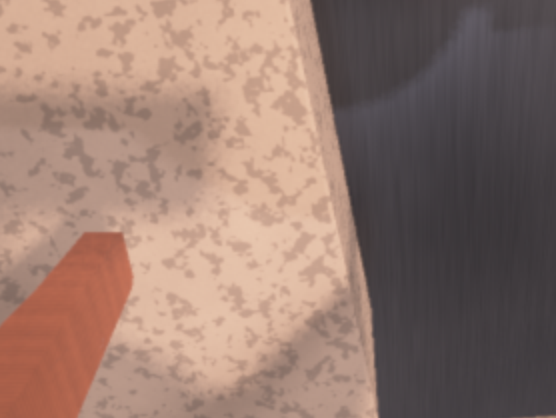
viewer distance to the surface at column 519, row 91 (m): 0.181
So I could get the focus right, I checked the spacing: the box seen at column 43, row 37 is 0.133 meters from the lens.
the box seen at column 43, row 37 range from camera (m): 0.133
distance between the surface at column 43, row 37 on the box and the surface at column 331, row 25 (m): 0.077
